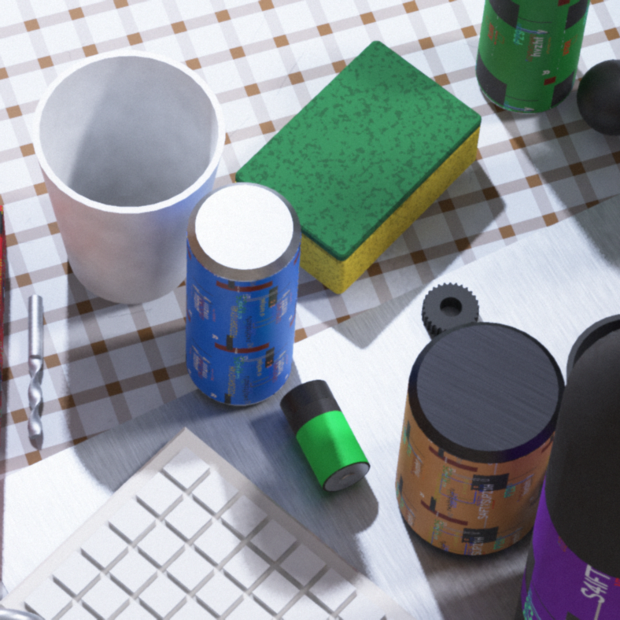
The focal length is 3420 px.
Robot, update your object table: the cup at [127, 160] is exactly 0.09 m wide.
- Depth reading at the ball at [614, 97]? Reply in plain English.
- The camera is 1.83 m from the ball at [614, 97].
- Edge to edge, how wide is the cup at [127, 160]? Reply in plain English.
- 0.09 m
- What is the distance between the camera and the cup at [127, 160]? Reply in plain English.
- The depth is 1.79 m.
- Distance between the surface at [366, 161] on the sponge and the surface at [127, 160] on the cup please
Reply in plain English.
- I get 0.12 m.
